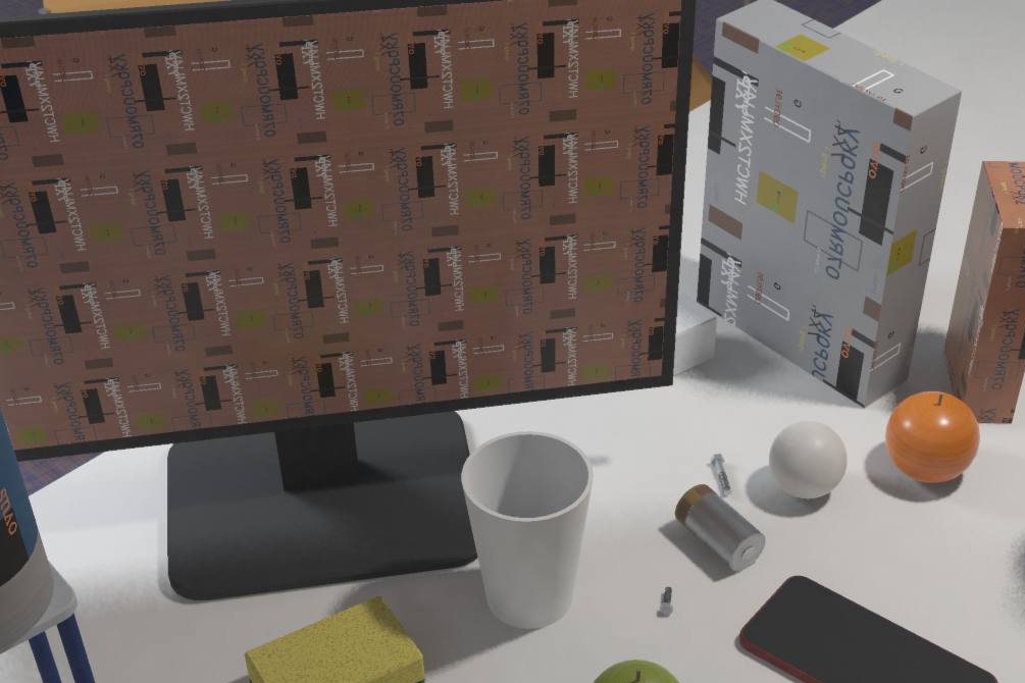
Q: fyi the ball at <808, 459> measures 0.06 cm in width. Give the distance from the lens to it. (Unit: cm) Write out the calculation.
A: 0.06 cm can't be right, so I'll go by the picture.
Real span ~ 5.5 cm
Edge pixels: (769, 459), (847, 459)
Span in the image = 847 - 769 = 78 px
Focal length ~ 1610 px
Depth = focal length * real span / span in the image = 1610 * 5.5 / 78 = 113.5 cm
